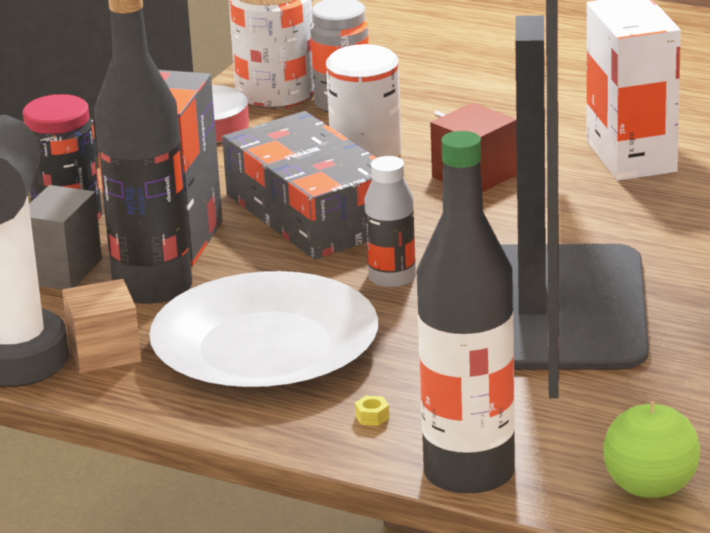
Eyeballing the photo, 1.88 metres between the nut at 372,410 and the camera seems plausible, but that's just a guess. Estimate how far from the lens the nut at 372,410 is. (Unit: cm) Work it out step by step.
Actual size ≈ 2.8 cm
Opposite edges: (355, 410), (388, 410)
Apparent size = 388 − 355 = 33 px
Focal length ≈ 2420 px
Depth = focal length × actual size / apparent size = 2420 × 2.8 / 33 = 205.3 cm
